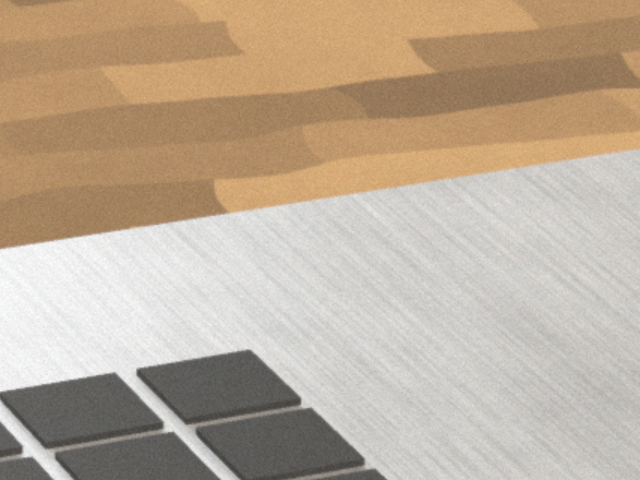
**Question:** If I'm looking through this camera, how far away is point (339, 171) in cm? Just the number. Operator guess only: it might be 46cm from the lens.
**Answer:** 77.2

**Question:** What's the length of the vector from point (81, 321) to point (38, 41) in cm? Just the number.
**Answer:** 13.3

